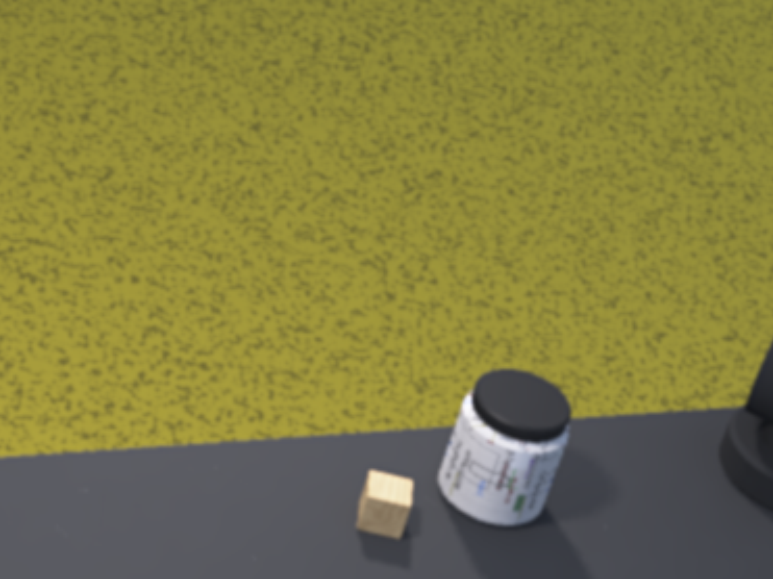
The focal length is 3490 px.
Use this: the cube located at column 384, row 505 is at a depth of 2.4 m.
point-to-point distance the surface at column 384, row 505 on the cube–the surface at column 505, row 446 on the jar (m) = 0.09
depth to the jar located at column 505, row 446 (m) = 2.42
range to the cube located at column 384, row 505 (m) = 2.4
